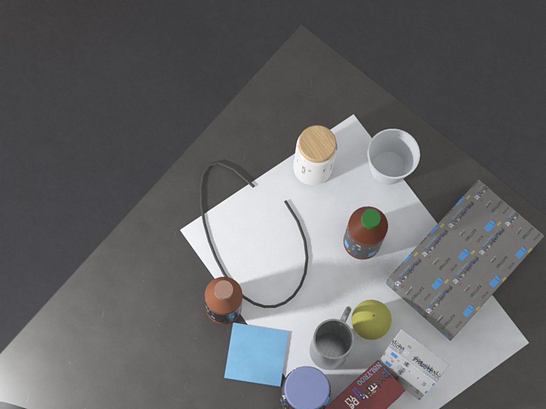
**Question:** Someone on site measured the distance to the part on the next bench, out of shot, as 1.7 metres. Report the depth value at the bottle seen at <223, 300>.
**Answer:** 2.1 metres.

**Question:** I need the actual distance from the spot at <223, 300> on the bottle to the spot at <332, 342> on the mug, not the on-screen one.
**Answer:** 0.2 metres.

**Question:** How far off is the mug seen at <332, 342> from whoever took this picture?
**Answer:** 2.3 metres.

